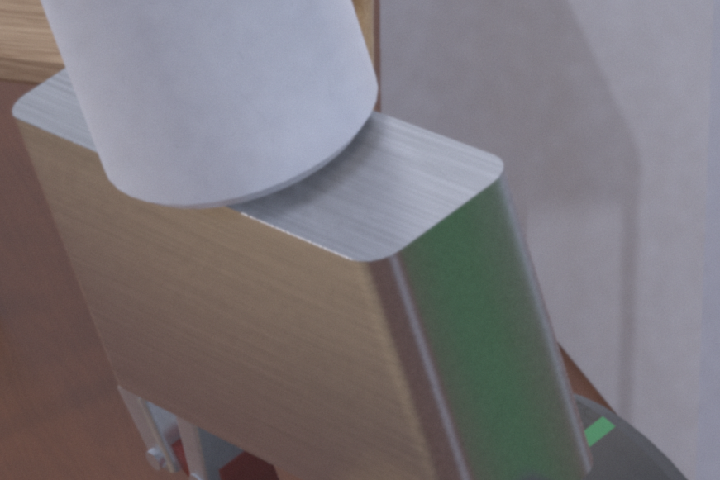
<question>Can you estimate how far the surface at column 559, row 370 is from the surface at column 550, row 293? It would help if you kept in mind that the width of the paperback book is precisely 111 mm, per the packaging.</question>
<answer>2586 mm.</answer>
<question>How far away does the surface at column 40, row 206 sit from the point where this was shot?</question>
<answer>3456 mm.</answer>
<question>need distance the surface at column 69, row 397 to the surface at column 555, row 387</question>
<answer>2526 mm.</answer>
